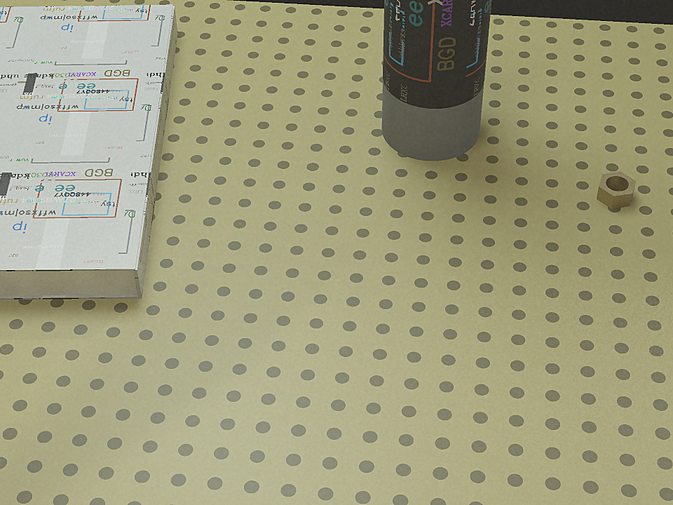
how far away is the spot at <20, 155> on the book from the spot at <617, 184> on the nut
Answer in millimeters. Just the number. 346
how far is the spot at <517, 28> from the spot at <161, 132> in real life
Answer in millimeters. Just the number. 254
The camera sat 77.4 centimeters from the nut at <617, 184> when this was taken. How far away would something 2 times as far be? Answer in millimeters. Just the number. 1548
